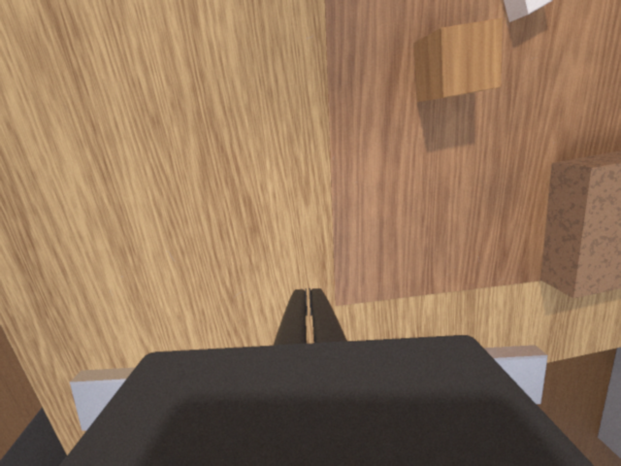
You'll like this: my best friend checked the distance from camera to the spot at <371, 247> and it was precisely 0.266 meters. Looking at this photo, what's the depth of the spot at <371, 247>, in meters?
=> Along the camera's viewing axis, the spot at <371, 247> is 0.266 m out.
